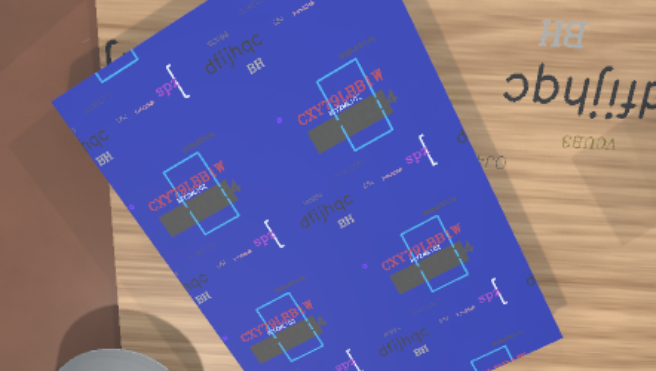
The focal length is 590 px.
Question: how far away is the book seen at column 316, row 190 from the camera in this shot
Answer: 289 mm

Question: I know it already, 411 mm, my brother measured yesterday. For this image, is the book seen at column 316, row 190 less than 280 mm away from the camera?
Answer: no

